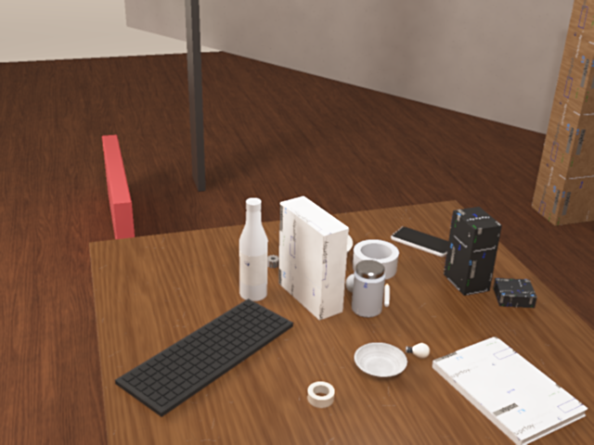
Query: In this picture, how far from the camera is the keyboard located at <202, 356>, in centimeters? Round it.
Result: 141 cm.
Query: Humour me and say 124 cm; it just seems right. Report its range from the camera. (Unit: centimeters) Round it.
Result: 141 cm.
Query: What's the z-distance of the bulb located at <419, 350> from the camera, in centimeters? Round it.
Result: 143 cm.
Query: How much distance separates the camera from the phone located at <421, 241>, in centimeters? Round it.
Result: 184 cm.
